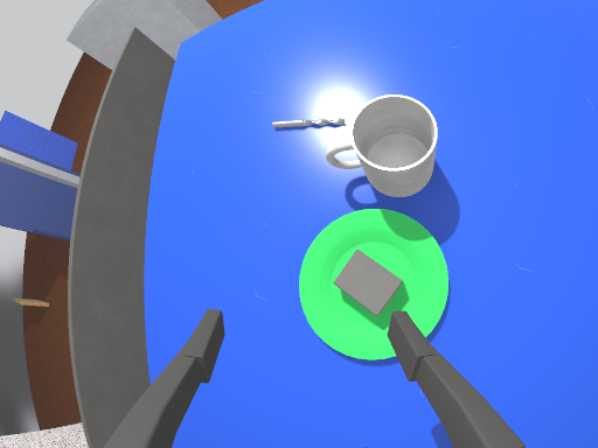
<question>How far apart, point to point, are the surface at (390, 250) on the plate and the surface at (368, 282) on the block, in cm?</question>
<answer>5.2 centimeters</answer>
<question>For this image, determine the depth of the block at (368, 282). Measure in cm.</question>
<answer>29 centimeters</answer>
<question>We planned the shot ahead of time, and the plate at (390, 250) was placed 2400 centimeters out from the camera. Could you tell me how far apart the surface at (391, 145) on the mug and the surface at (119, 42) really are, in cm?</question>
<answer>172.4 centimeters</answer>
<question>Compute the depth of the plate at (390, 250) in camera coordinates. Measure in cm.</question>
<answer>That 2400 centimeters doesn't fit this picture. I'd estimate 31.4 centimeters.</answer>
